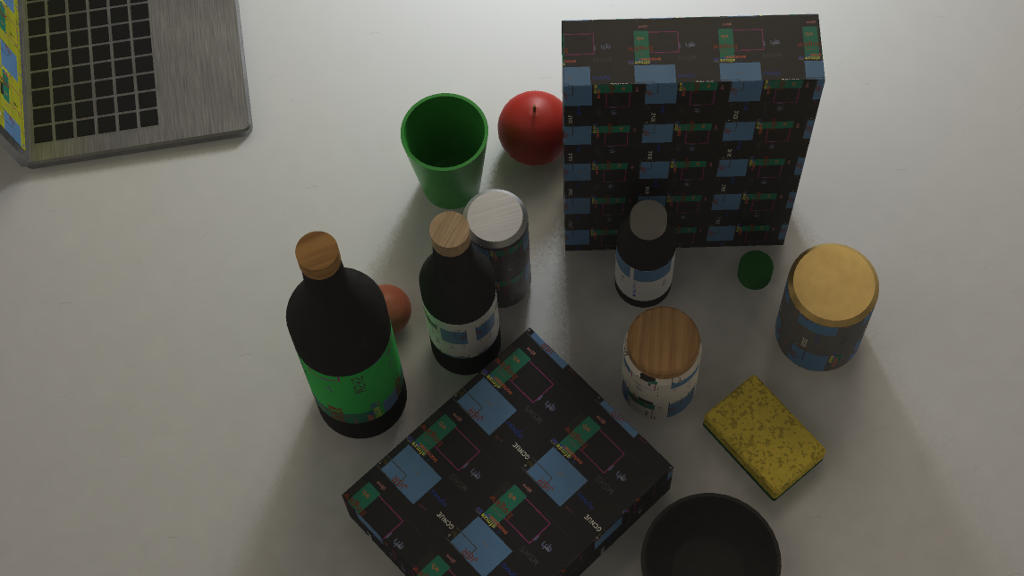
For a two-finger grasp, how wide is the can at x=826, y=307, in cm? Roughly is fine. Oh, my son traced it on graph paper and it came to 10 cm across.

10 cm, going by the figure you gave.

